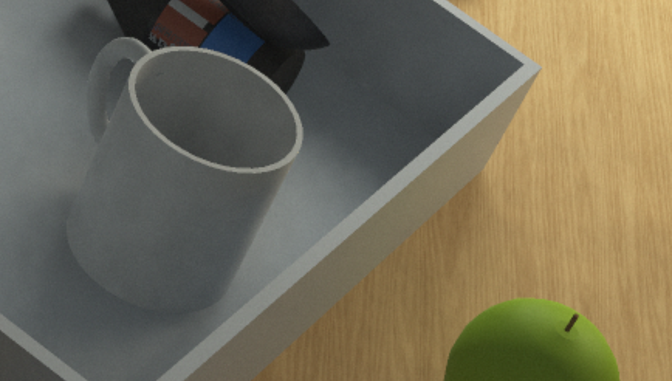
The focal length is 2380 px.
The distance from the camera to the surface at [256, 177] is 107 cm.
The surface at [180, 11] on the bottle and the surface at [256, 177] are 18 cm apart.
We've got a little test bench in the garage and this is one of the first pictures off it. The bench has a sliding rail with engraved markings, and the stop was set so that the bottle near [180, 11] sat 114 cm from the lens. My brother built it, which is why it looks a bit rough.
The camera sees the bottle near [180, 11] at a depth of 114 cm.
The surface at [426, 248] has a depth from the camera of 115 cm.
